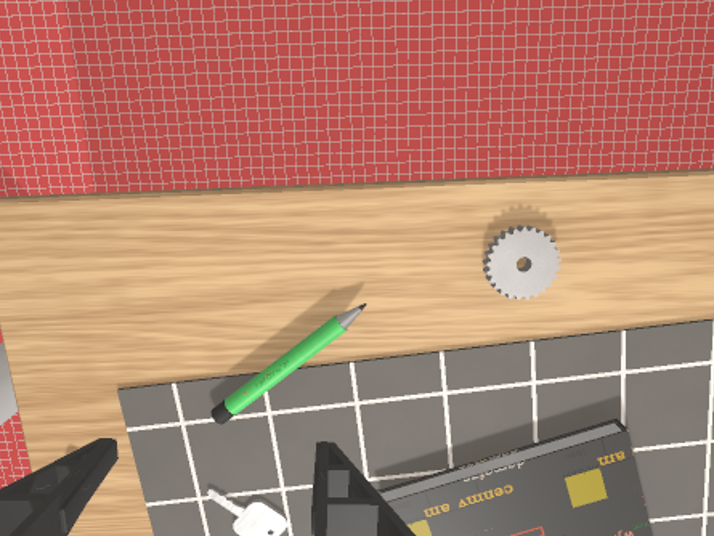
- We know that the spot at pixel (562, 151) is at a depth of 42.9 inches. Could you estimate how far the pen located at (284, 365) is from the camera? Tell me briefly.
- 12.7 inches from the camera.
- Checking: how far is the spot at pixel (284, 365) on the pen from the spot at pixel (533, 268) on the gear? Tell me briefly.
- 6.5 inches
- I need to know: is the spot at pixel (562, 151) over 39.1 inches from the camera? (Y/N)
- Y.
